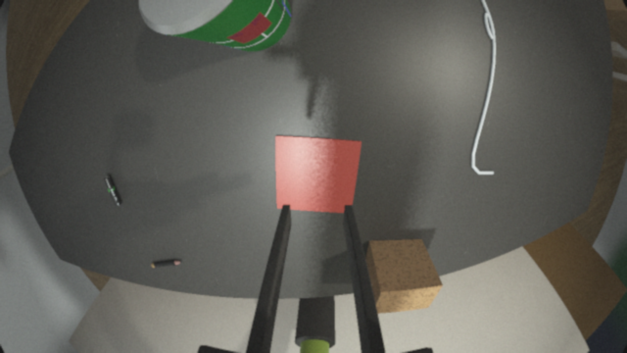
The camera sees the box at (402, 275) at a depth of 213 mm.
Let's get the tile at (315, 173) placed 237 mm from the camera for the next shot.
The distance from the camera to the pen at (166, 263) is 310 mm.
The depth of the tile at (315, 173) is 228 mm.
